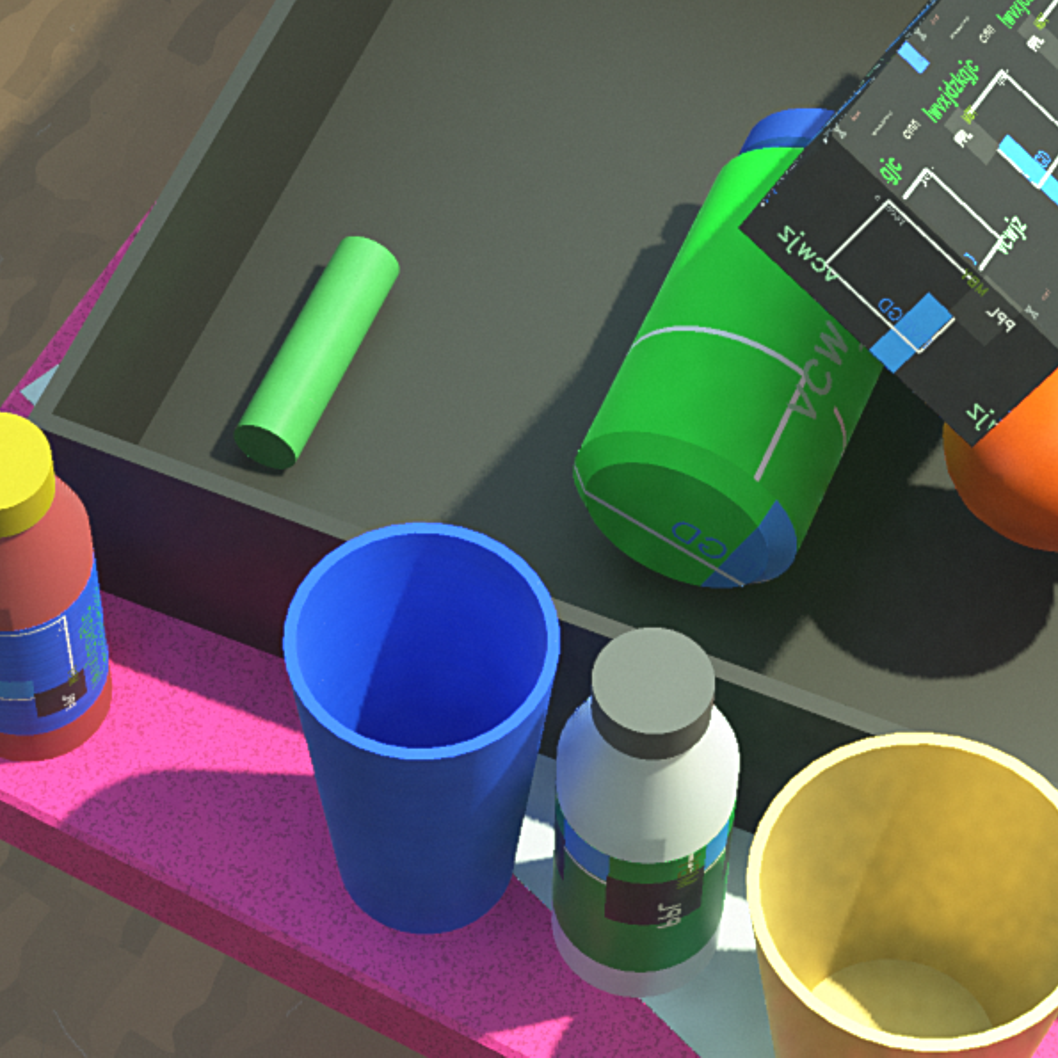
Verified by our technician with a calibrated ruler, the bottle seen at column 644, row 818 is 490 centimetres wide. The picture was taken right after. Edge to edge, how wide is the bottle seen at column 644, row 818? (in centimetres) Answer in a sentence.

That 490 centimetres doesn't fit this picture. I'd estimate 4.5 centimetres.

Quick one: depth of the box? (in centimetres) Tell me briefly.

Around 105.7 centimetres.

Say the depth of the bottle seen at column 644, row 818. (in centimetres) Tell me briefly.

Looks like 103.3 centimetres.

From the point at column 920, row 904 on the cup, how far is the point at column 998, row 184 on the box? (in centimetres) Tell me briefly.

About 19 centimetres, straight-line.

